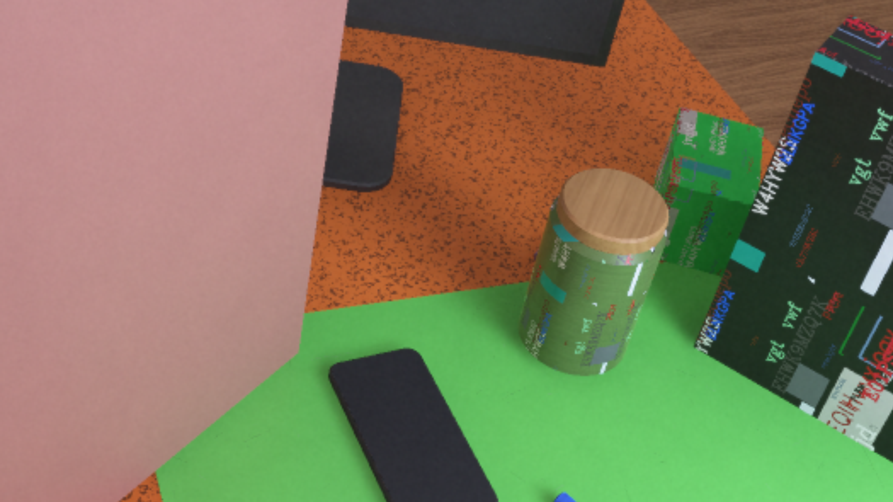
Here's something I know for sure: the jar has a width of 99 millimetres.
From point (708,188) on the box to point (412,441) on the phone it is 396 millimetres.
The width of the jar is 99 millimetres.
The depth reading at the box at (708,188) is 1347 millimetres.
